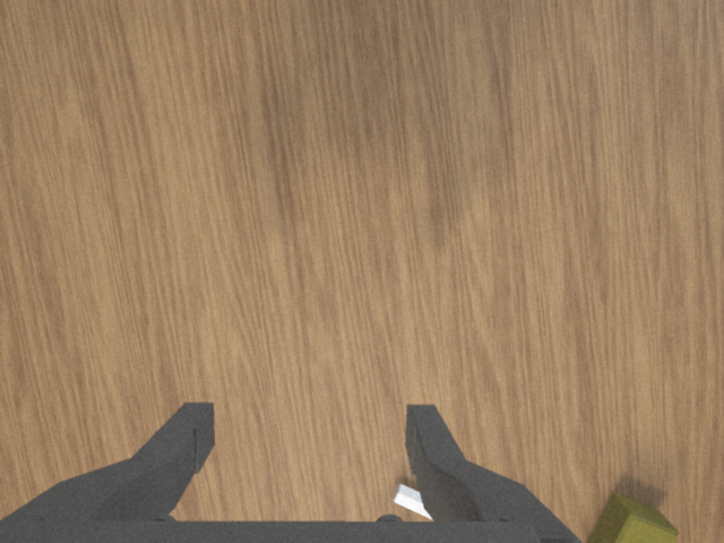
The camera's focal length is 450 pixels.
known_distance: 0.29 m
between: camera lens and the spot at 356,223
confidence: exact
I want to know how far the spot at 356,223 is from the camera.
0.29 m
